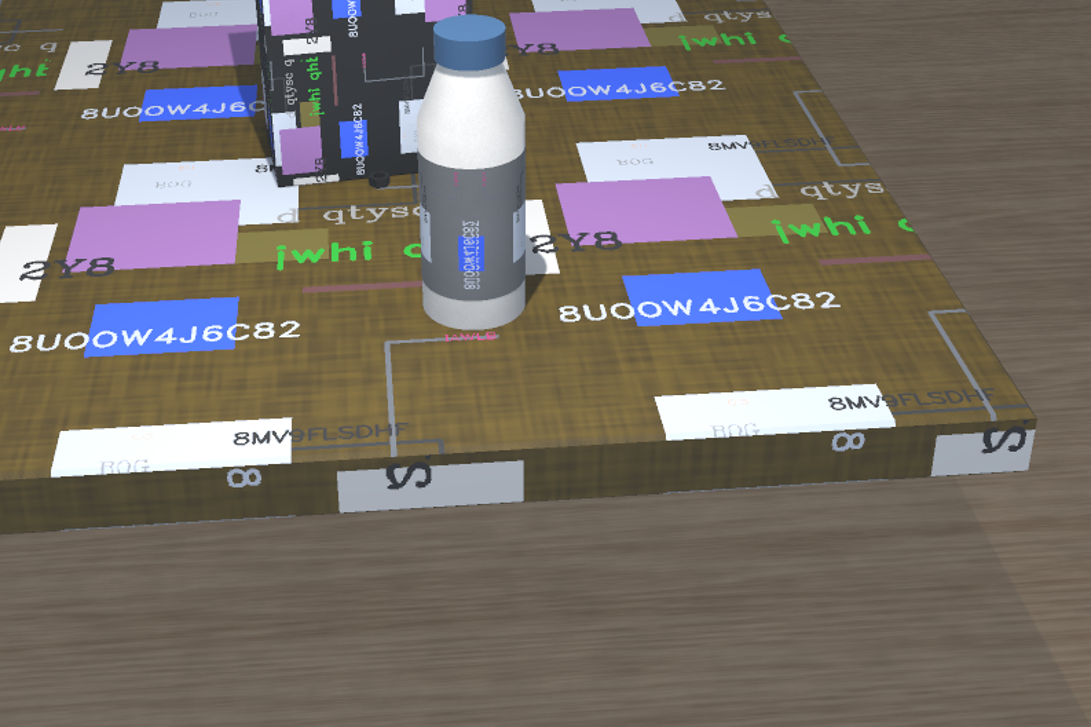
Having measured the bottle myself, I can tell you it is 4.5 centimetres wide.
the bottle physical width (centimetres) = 4.5
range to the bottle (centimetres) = 69
